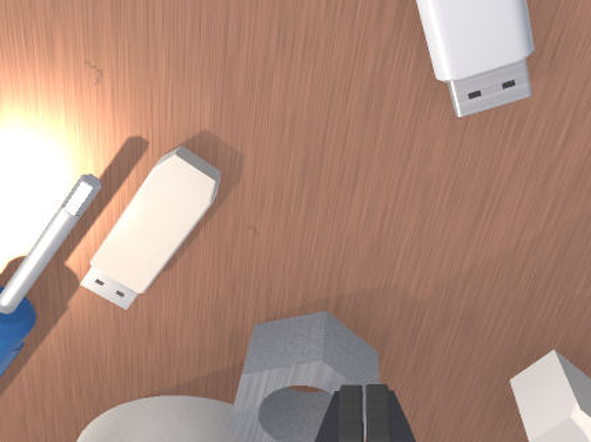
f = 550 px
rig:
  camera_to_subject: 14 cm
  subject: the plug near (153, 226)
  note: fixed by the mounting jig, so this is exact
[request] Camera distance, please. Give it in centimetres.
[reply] 14 cm
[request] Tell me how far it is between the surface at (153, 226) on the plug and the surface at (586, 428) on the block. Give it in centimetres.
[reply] about 12.5 cm
